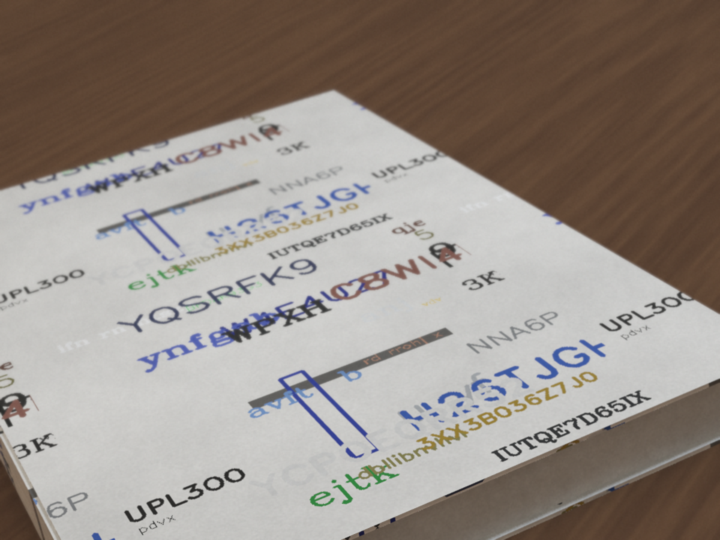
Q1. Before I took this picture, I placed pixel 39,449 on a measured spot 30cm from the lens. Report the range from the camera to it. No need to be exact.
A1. 30cm.

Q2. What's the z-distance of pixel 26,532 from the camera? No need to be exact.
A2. 30cm.

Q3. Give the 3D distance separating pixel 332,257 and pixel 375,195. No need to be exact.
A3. 4cm.

